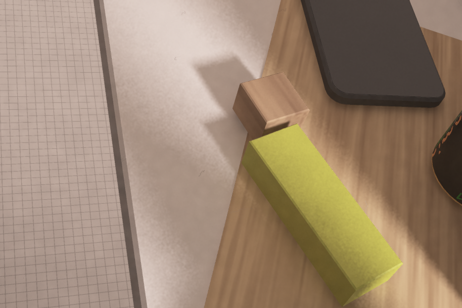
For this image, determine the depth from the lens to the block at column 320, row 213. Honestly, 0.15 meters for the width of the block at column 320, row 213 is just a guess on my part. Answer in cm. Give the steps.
Real size: about 3.3 cm
Edges: (289, 231), (348, 190)
Apparent size = sqrt((348 - 289)^2 + (231 - 190)^2) = 72 px
Focal length: about 650 px
Distance from the camera = focal length * real size / apparent size = 650 * 3.3 / 72 = 29.8 cm
